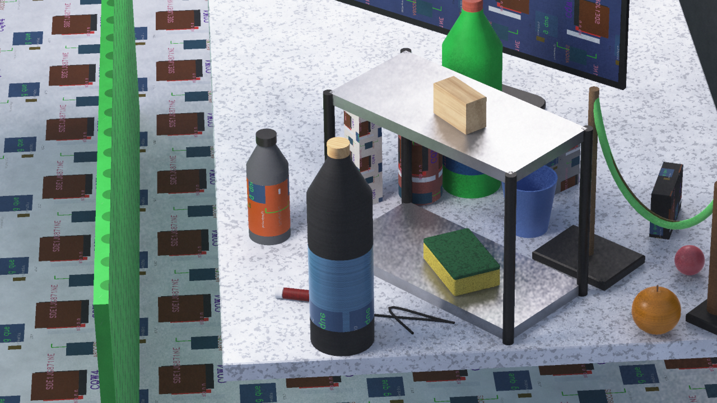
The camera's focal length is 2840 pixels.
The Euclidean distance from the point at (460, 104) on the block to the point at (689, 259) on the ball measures 1.4ft.
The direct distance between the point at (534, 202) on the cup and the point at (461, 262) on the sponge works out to 0.6ft.
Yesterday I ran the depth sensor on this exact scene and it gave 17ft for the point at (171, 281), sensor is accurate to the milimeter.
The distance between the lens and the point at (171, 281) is 17ft.
